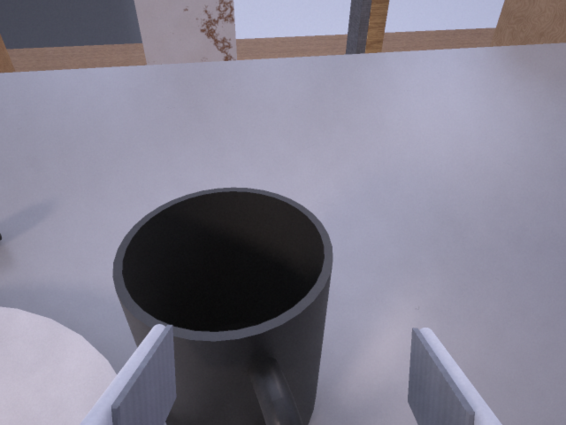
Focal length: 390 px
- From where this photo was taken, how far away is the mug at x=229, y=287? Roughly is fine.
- Seen from the camera, the mug at x=229, y=287 lies at a depth of 20 cm.
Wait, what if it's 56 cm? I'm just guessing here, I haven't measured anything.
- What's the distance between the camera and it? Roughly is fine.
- The mug at x=229, y=287 is at a depth of 20 cm.
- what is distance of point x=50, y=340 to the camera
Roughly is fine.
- The camera sees point x=50, y=340 at a depth of 20 cm.
